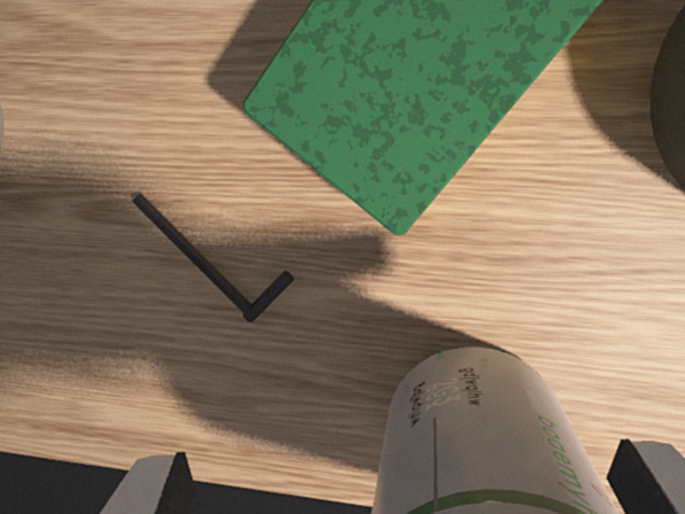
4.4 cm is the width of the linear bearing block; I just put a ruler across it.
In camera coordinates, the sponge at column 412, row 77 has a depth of 14 cm.
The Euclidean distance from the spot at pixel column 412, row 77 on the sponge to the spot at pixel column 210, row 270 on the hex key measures 11 cm.
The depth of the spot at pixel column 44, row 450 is 23 cm.
